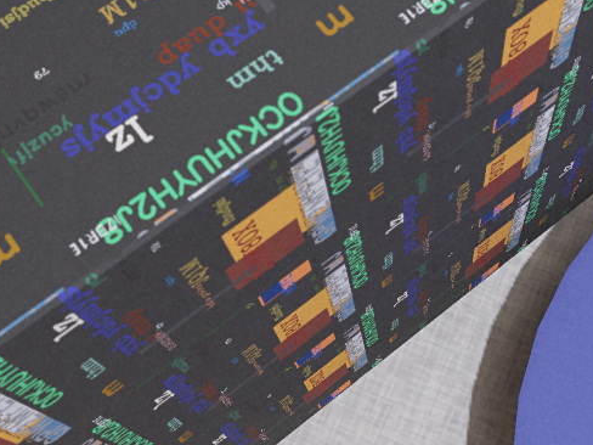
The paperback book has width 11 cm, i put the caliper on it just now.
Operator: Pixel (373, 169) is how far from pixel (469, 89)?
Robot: 2.1 cm
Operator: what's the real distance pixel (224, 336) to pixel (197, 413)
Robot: 3.5 cm
